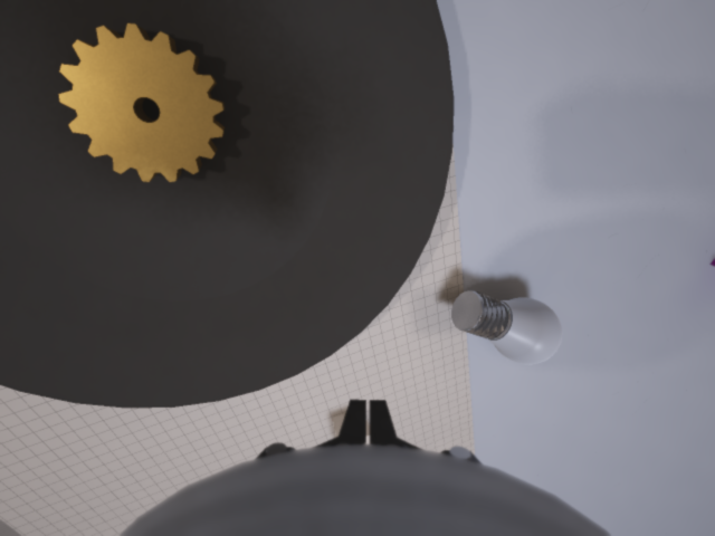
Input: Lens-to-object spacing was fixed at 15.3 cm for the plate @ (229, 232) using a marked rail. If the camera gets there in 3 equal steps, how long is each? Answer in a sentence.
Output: That comes to 5.1 cm.
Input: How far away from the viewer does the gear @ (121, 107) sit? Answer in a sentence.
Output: The camera is separated from the gear @ (121, 107) by 11.5 cm.
